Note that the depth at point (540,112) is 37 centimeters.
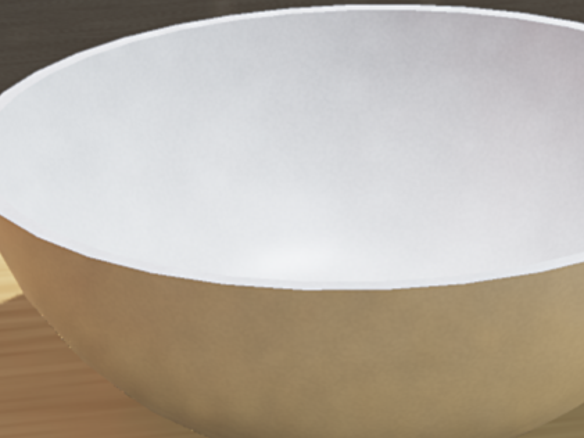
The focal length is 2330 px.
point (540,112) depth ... 37 centimeters.
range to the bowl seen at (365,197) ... 38 centimeters.
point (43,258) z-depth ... 30 centimeters.
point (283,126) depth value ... 38 centimeters.
